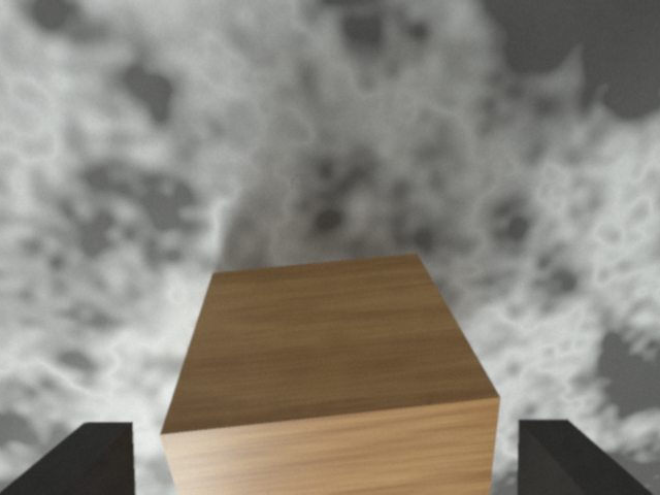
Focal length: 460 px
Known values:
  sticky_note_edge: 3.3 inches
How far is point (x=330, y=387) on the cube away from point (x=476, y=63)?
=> ~3.1 inches
